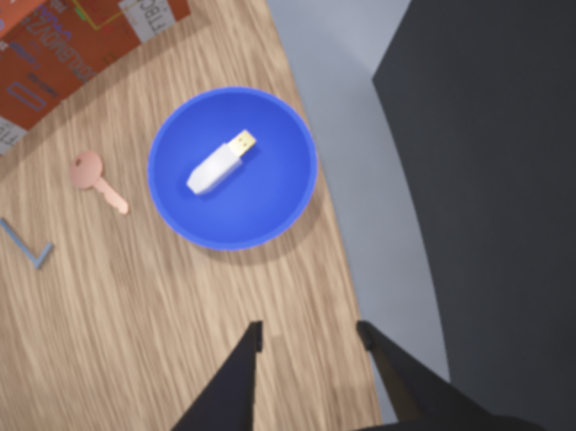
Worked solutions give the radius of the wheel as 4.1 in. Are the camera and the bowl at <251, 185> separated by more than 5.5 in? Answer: yes
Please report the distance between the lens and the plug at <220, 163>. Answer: 6.9 in
